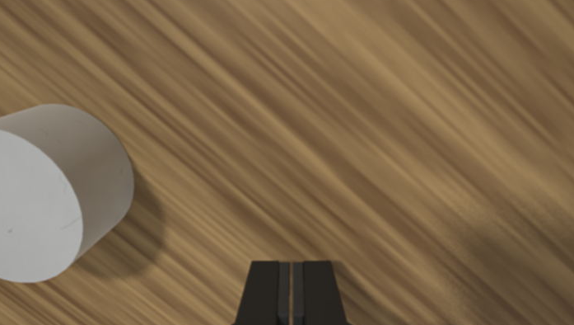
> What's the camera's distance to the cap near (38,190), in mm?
Roughly 96 mm.
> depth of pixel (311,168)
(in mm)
108 mm, roughly.
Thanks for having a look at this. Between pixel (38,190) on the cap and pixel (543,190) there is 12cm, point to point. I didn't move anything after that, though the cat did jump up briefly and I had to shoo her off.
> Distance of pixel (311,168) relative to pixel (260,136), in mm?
Straight line: 16 mm.
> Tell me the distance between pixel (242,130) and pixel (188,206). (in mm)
Straight line: 28 mm.
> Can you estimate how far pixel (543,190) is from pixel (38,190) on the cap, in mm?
It comes to 120 mm.
